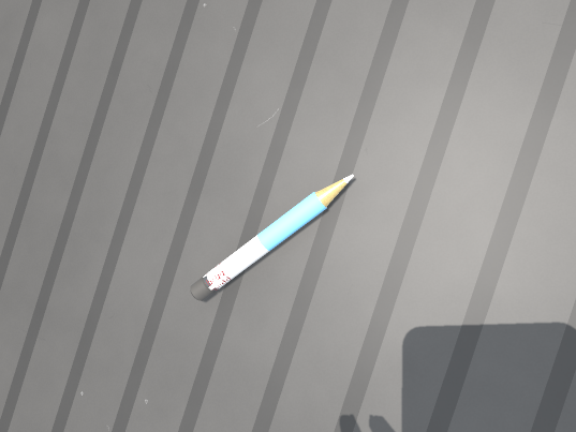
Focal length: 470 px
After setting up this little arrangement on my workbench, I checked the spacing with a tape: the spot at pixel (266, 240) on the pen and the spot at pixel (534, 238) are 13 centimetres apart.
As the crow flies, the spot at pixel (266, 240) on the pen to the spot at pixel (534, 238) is 13 centimetres.
